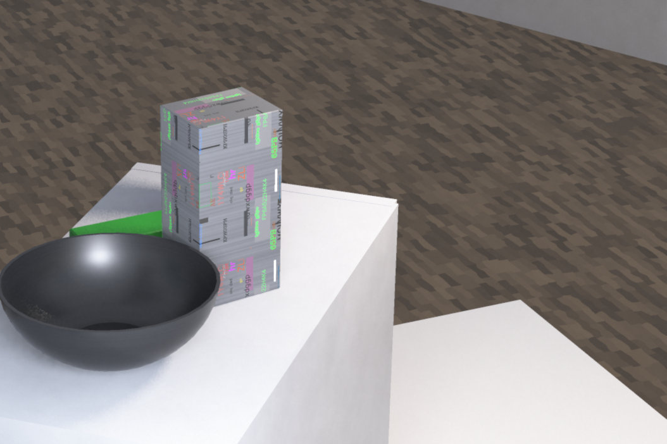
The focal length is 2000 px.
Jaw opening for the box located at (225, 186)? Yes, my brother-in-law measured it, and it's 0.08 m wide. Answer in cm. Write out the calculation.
Physical size = 8.0 cm (given)
No estimate is needed, so the answer is 8.0 cm.
